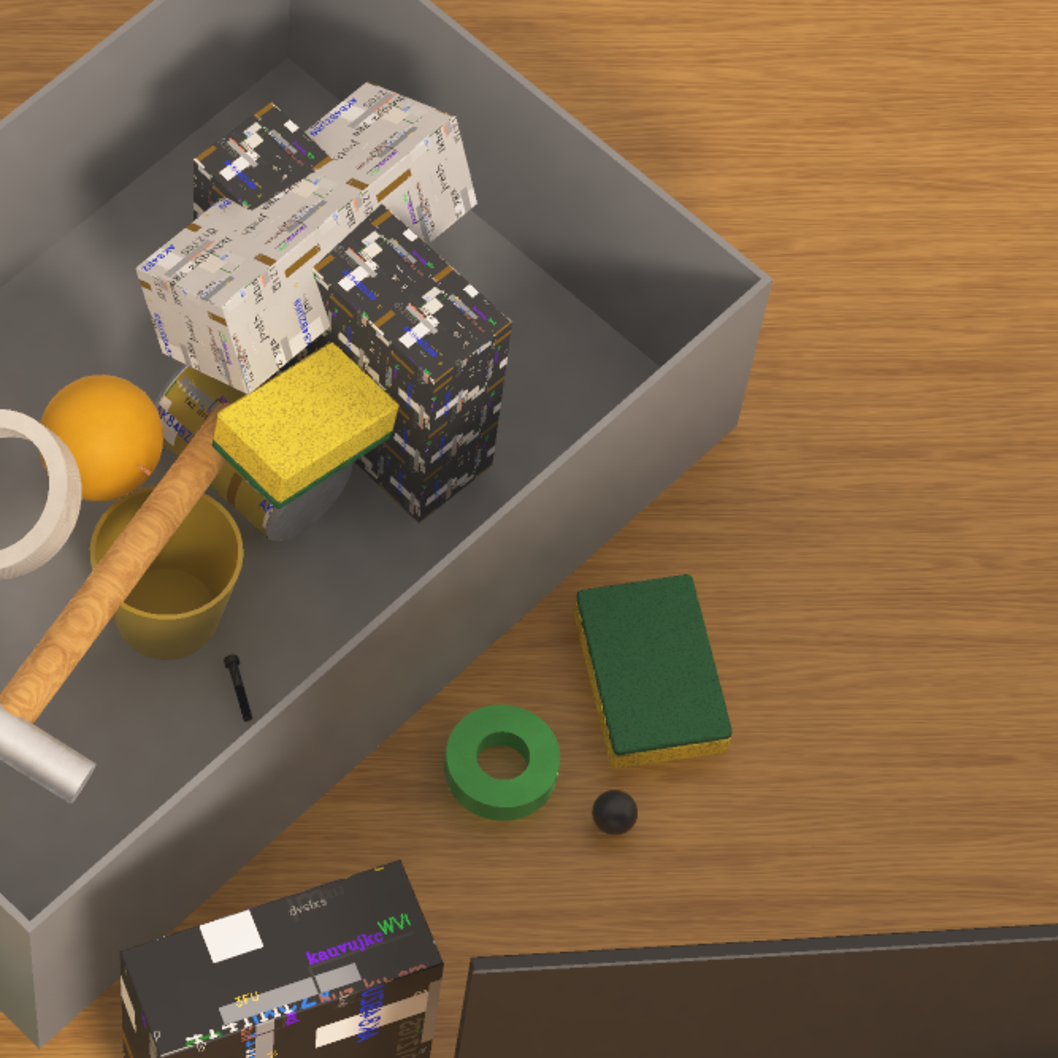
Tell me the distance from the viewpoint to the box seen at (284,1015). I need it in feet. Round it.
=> Around 7 feet
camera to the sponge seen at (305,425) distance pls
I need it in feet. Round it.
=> Around 8 feet
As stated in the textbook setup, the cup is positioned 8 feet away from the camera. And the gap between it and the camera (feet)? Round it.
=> 8 feet
